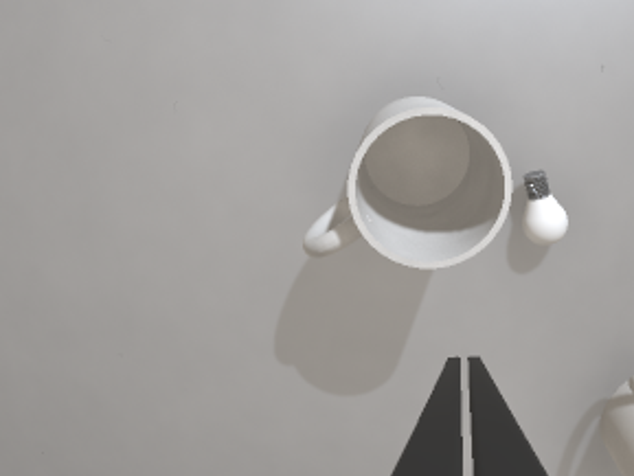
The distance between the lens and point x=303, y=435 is 0.381 m.
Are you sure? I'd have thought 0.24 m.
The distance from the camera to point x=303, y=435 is 0.381 m.
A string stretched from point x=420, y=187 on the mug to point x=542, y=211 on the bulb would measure 0.073 m.
